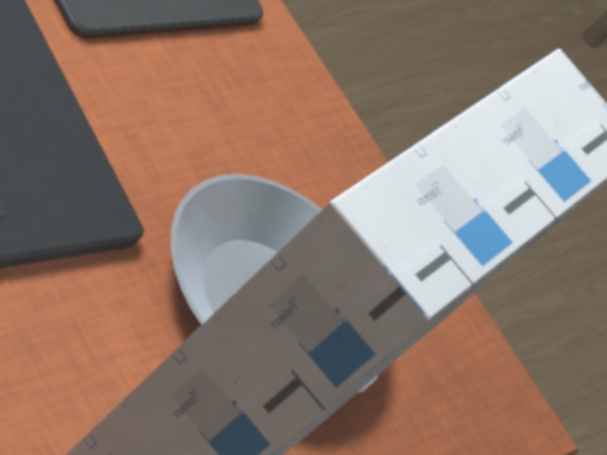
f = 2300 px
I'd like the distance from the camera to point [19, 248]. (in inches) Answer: 44.6in.
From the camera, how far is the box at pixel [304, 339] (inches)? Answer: Roughly 34.5in.
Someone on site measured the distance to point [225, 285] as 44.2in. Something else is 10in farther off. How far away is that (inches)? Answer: It works out to 54.2in.
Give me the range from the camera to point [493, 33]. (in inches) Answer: Depth: 110.6in.
